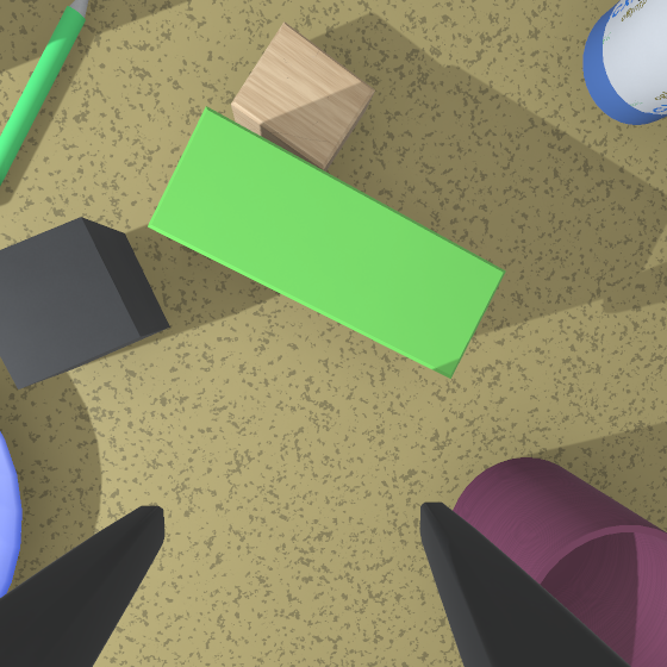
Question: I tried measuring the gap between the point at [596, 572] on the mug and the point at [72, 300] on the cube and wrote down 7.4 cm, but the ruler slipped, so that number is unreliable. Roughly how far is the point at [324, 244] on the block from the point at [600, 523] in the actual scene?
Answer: 15.5 cm

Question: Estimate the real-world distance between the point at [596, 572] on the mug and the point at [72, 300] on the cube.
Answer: 29 cm

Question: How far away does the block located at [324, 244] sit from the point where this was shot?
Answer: 17 cm

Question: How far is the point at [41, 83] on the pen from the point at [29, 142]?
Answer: 2.6 cm

